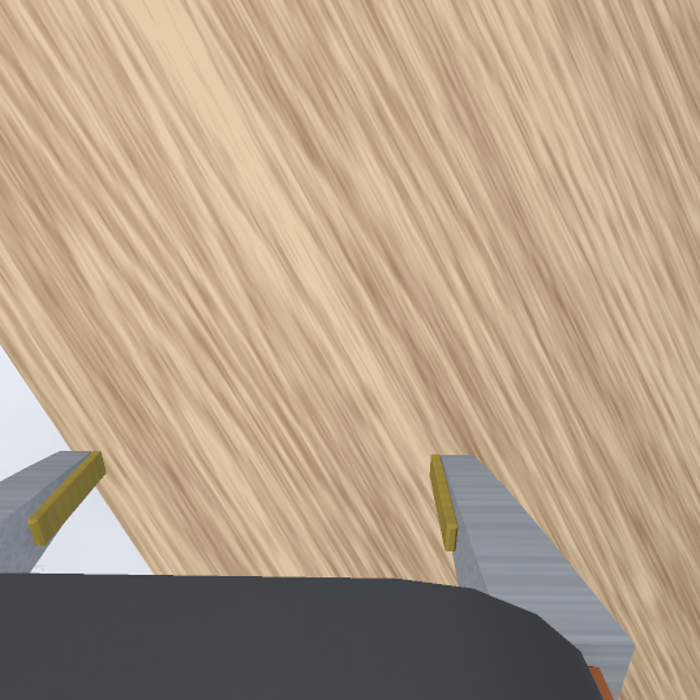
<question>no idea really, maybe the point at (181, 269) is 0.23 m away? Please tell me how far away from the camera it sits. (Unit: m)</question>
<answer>0.104</answer>
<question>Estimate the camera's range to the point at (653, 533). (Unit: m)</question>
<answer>0.121</answer>
